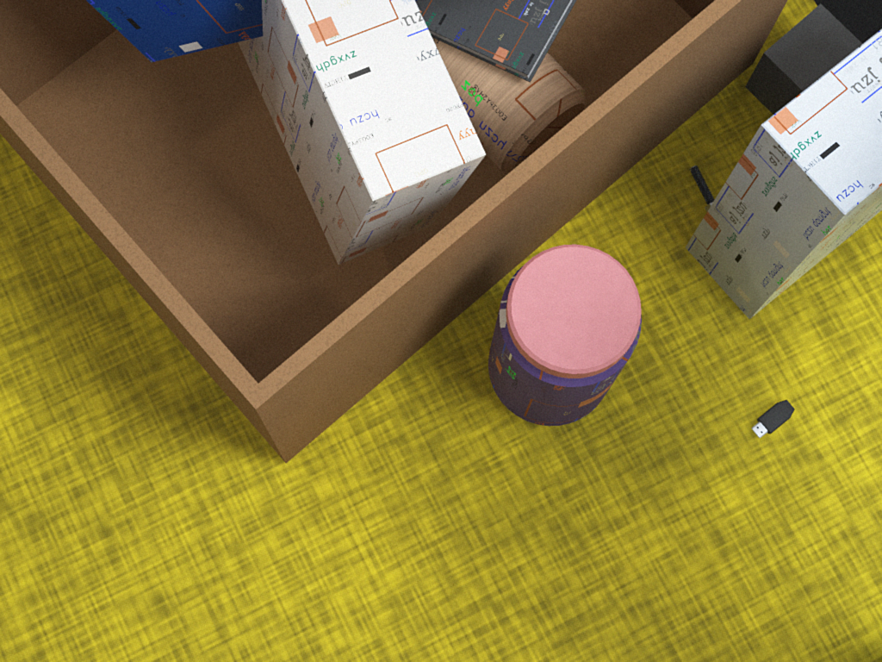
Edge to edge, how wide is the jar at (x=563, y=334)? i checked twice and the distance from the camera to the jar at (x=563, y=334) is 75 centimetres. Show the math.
Distance from the camera = 75.0 cm, as given
Opposite edges: (500, 304), (624, 365)
Size in the image = √((624 − 500)² + (365 − 304)²) = 138 px
Focal length ≈ 1400 px
Physical size = distance from the camera × size in the image ÷ focal length = 75.0 × 138 ÷ 1400 = 7.4 cm
